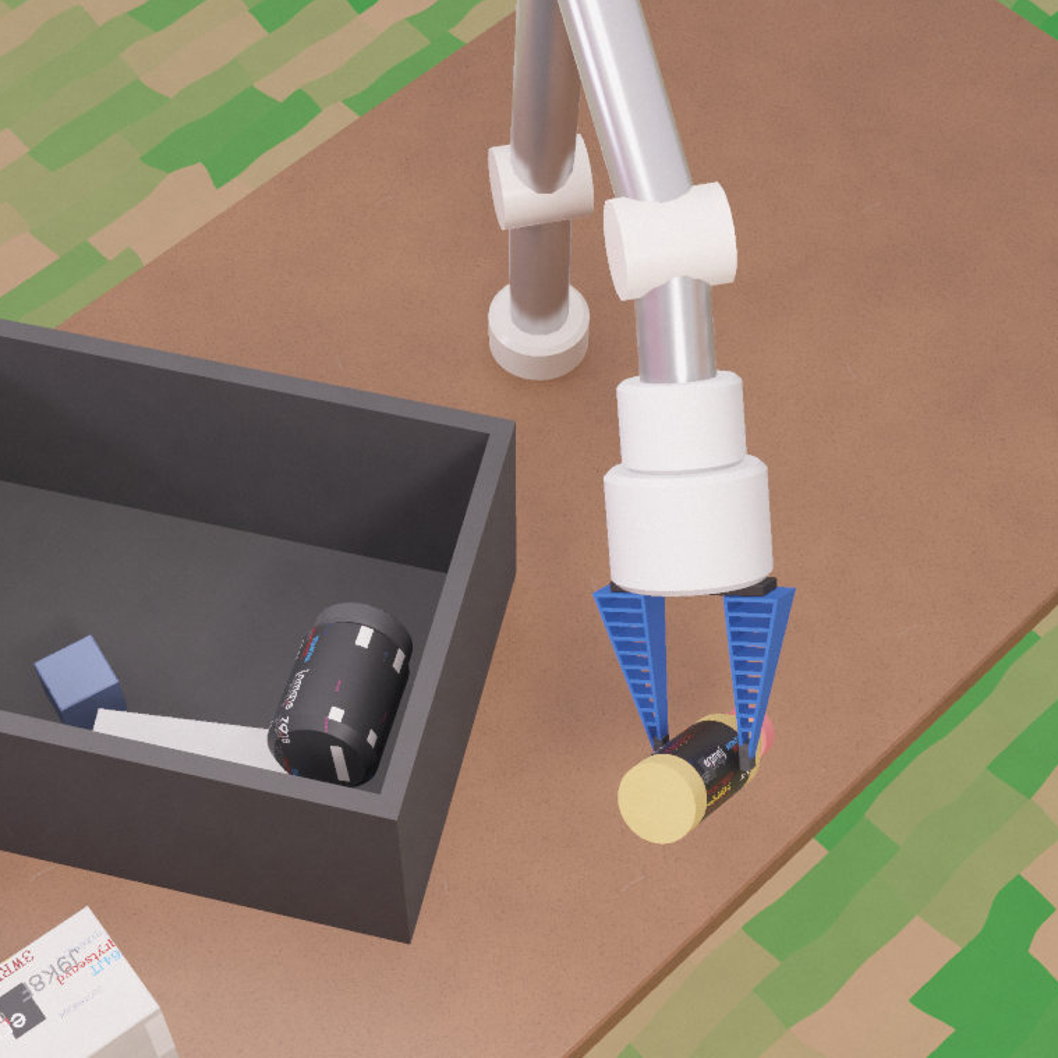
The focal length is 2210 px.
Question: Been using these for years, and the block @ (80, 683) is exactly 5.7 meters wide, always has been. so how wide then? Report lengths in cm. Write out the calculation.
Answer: 5.7 meters can't be right, so I'll go by the picture.
Depth ~ 133.0 cm
Edge pixels: (51, 702), (111, 670)
Size in the image = sqrt((111 - 51)**2 + (702 - 670)**2) = 68 px
Real size = depth * size in the image / focal length = 133.0 * 68 / 2210 = 4.1 cm
